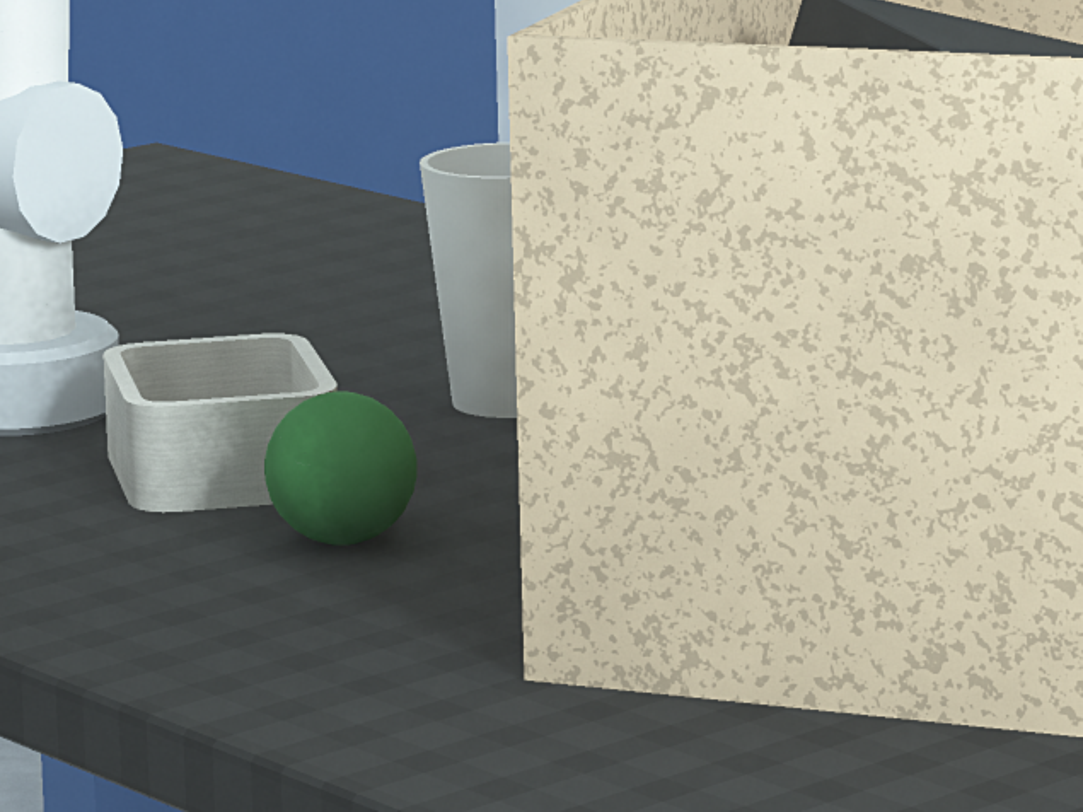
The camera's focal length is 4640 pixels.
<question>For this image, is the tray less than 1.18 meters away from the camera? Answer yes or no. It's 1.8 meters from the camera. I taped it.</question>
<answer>no</answer>
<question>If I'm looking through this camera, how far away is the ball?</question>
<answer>around 1.72 meters</answer>
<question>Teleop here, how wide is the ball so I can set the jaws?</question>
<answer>around 0.06 meters</answer>
